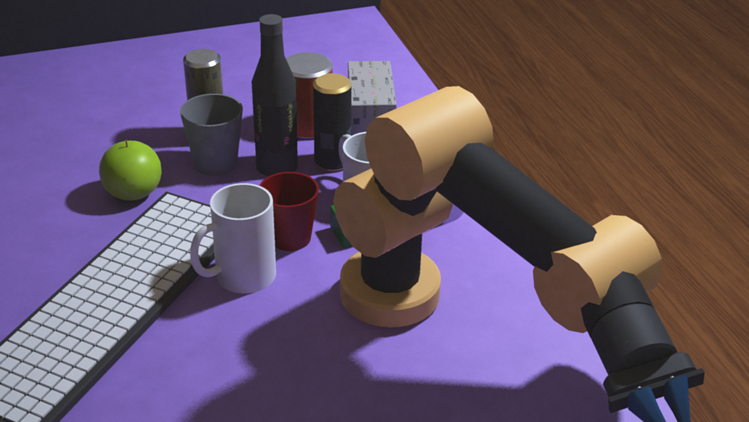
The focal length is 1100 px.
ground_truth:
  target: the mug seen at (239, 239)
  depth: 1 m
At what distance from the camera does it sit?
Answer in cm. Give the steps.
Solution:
Distance from the camera = 100.0 cm, as given
There's nothing to calculate: the depth is 100.0 cm.
